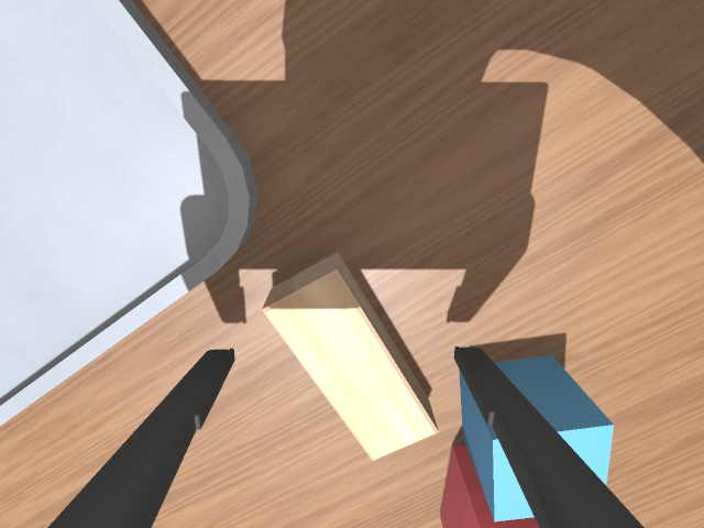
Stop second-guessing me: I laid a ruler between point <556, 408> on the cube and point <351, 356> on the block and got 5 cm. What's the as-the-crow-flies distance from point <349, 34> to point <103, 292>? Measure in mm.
It comes to 85 millimetres.
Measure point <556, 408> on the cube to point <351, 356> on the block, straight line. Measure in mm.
It comes to 50 millimetres.
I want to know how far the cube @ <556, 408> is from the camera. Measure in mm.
The depth is 89 millimetres.
